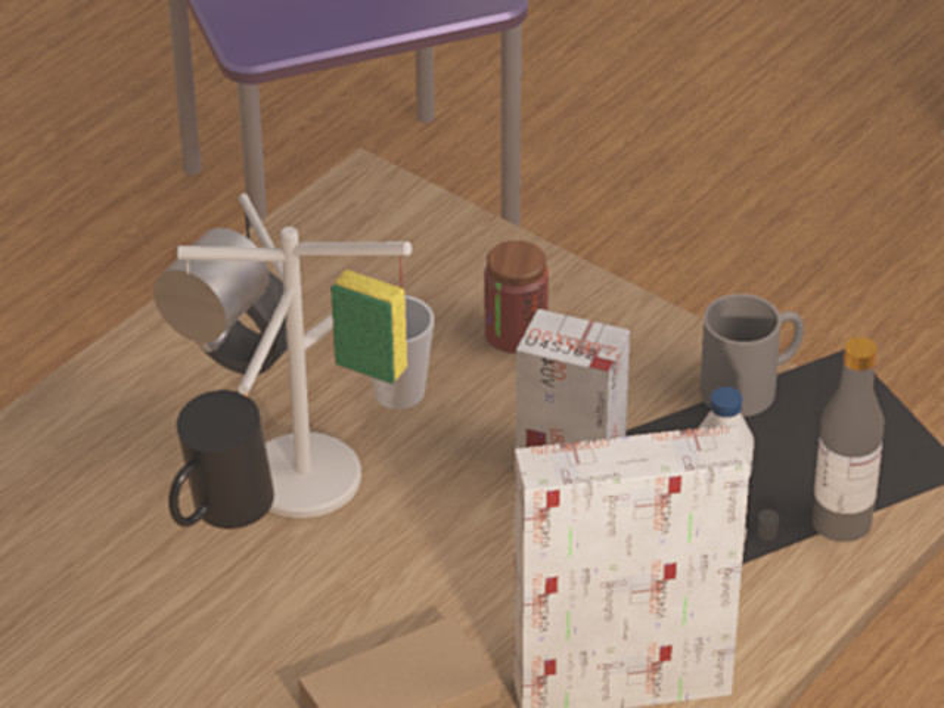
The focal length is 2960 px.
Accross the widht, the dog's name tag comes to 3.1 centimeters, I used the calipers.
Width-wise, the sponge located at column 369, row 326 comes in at 7 centimeters.
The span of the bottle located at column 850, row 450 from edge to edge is 6 centimeters.
